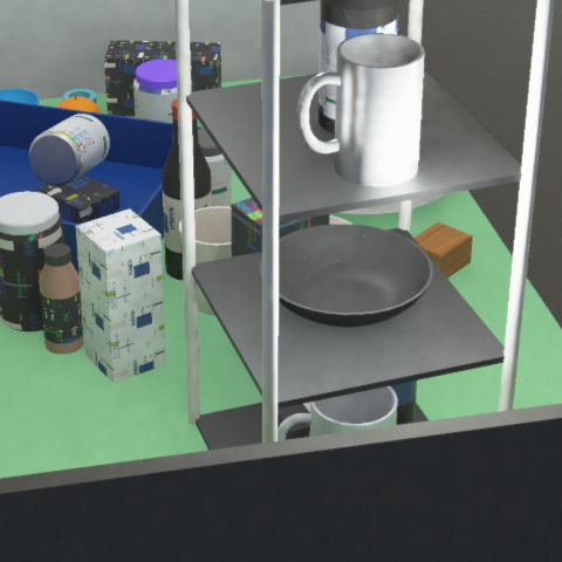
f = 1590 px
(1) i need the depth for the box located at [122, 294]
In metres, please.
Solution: 1.75
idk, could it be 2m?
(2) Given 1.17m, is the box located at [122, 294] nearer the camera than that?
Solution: No.
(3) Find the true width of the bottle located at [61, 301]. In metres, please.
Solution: 0.04
